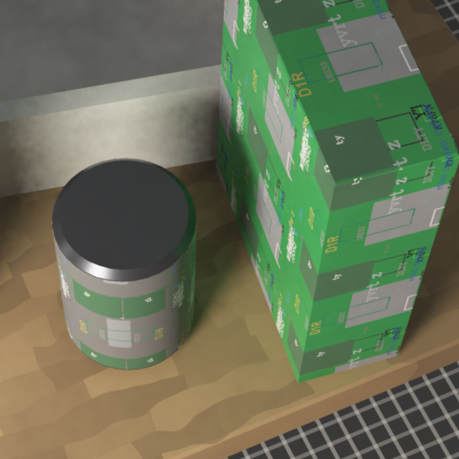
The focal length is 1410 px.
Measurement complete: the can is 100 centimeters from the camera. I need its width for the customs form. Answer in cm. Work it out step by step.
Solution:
Distance = 100.0 cm (as stated)
Edges: (57, 264), (195, 264)
Size in pixels = 195 - 57 = 138 px
Actual size = distance * size in pixels / focal length = 100.0 * 138 / 1410 = 9.8 cm
